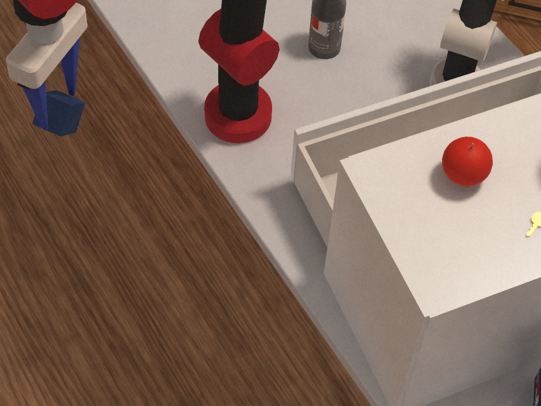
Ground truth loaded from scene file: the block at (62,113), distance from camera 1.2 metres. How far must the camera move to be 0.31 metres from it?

That comes to 0.89 metres.

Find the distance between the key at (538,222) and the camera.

The range from the camera to the key at (538,222) is 1.15 metres.

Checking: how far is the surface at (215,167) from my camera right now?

The range from the camera to the surface at (215,167) is 1.46 metres.

